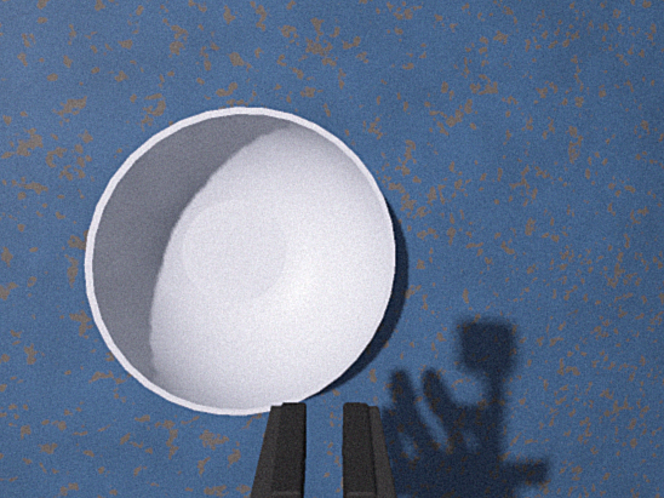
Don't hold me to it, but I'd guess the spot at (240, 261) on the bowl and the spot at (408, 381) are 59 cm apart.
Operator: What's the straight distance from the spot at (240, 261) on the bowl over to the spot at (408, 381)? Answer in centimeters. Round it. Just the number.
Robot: 15
